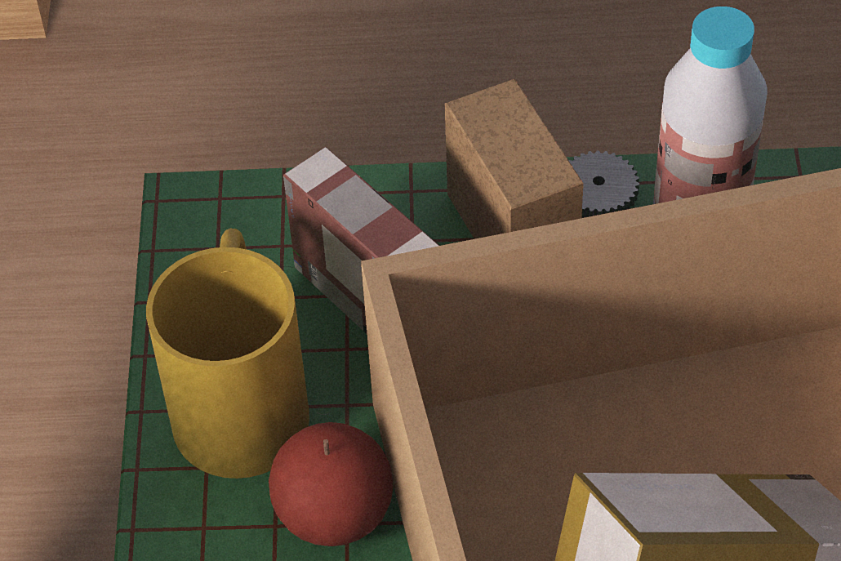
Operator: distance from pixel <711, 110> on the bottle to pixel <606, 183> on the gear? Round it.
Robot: 5 inches
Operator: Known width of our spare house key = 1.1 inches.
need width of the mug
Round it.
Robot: 3 inches
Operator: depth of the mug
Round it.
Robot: 41 inches
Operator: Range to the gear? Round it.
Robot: 45 inches
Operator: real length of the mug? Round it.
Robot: 5 inches
